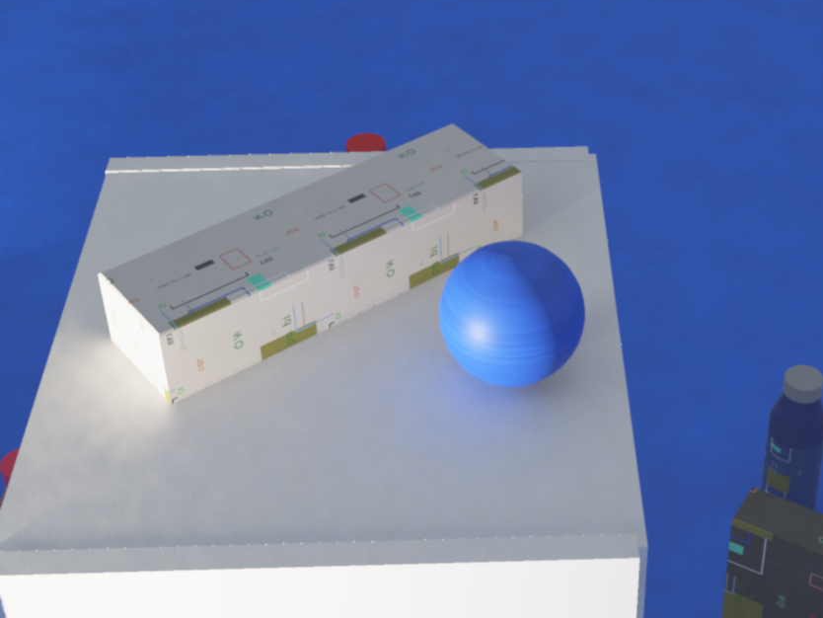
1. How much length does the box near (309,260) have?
approximately 183 mm
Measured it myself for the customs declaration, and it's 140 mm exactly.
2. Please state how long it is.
140 mm
